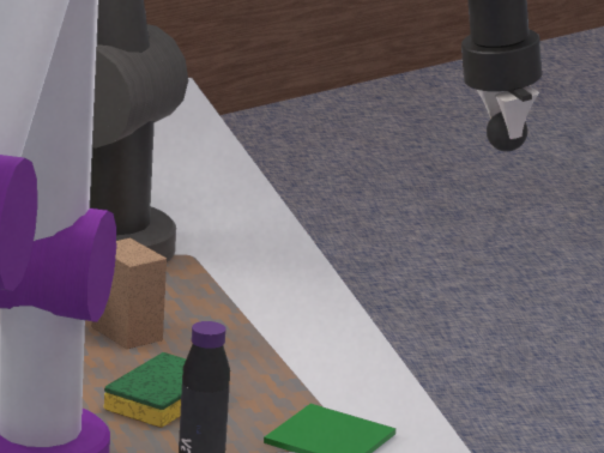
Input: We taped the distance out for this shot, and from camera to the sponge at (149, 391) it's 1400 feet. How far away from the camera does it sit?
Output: About 7.3 feet, going by the photo. Is 1400 feet a typo?
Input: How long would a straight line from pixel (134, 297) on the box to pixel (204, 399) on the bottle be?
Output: 0.9 feet
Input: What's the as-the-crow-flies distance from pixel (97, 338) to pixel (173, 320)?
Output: 0.3 feet
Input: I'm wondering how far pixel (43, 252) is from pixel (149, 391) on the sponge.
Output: 0.9 feet
